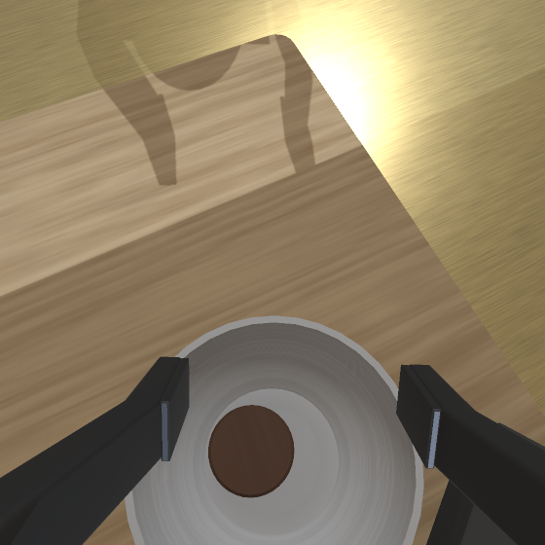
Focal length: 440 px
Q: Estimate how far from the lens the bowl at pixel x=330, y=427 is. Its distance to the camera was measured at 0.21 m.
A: 0.21 m
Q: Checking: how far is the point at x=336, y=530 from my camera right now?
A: 0.189 m
